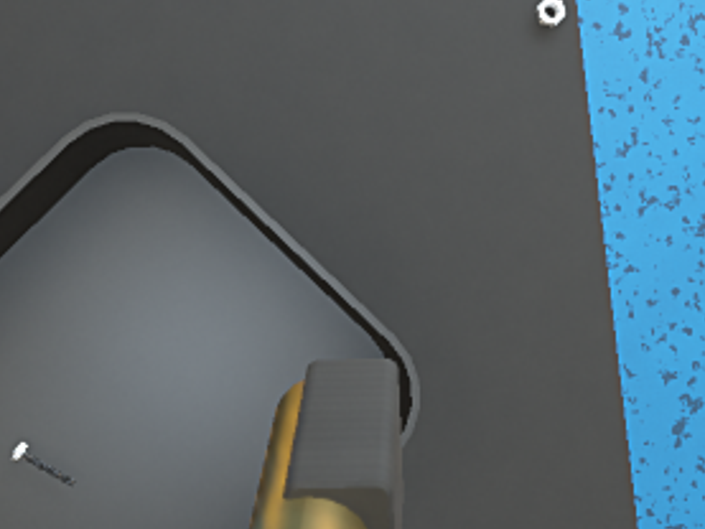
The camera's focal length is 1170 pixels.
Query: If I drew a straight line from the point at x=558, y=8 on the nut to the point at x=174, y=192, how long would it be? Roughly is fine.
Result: approximately 16 cm
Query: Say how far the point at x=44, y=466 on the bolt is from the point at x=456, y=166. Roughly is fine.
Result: approximately 18 cm
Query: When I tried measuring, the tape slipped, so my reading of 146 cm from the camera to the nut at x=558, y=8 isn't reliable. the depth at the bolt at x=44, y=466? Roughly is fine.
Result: approximately 42 cm
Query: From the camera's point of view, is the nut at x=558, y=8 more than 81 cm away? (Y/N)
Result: N
